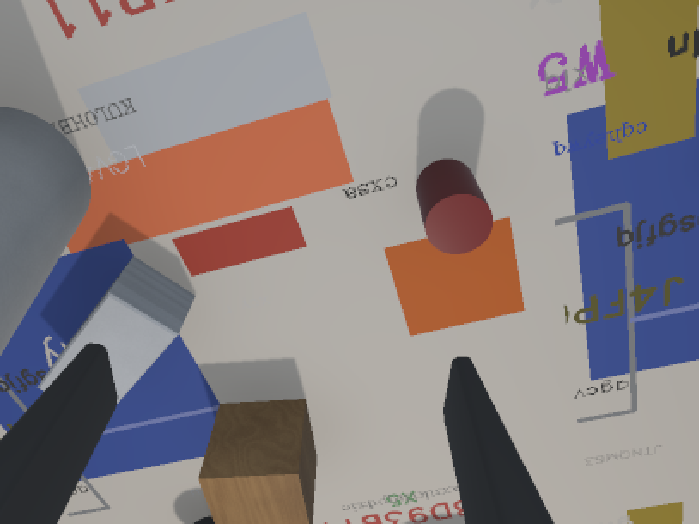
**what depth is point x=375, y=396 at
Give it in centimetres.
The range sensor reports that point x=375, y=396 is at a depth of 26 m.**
I think there's been a mix-up: it looks like 25.6 cm, not 26 m.

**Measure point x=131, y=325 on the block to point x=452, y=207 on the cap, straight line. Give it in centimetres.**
I get 12.6 cm.

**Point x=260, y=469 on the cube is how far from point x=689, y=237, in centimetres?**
Approximately 19.6 cm.

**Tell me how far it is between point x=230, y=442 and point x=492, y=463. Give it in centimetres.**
My estimate is 18.2 cm.

